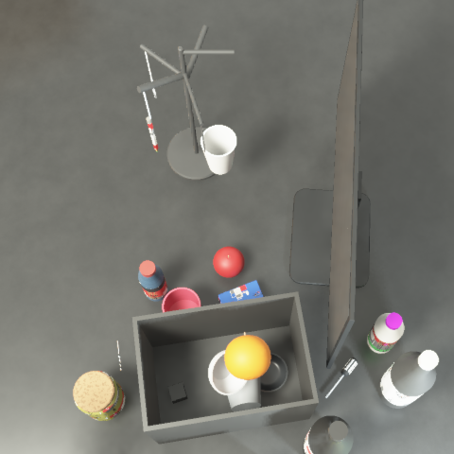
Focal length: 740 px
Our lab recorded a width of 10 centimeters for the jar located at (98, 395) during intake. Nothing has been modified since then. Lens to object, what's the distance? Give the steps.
Actual size: about 10.0 cm (given)
Edges: (83, 411), (114, 380)
Size in the image = sqrt((114 - 83)^2 + (411 - 380)^2) = 44 px
Distance from the camera = focal length * actual size / size in the image = 740 * 10.0 / 44 = 168.2 cm
